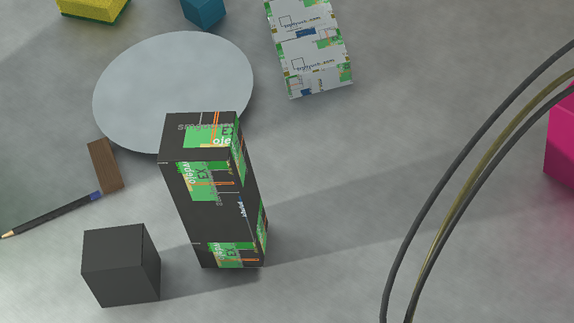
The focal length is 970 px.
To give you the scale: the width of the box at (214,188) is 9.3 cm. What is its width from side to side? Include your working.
Physical span = 9.3 cm, as given
Answer: 9.3 cm
